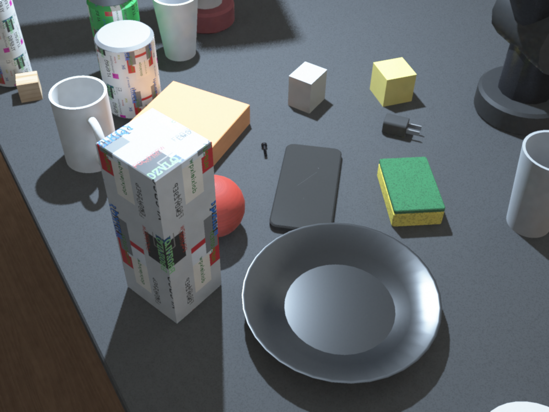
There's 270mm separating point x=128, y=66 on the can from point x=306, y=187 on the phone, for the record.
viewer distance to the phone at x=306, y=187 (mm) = 795
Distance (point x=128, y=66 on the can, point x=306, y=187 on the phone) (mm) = 270
